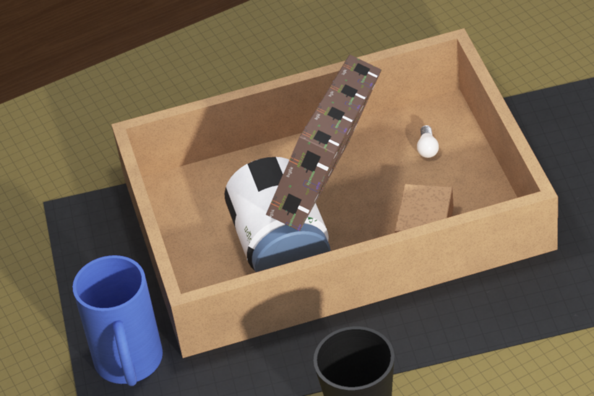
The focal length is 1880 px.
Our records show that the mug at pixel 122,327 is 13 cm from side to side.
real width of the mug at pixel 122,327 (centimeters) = 13
